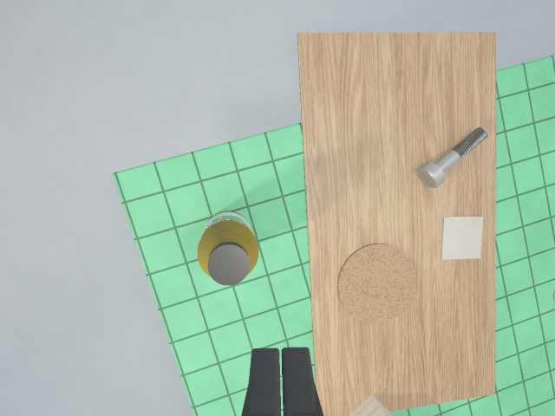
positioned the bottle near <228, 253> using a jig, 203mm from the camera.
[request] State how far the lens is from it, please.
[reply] 203mm
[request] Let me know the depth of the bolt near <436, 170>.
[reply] 315mm
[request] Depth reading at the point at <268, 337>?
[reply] 333mm
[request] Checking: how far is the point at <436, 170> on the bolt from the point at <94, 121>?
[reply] 902mm
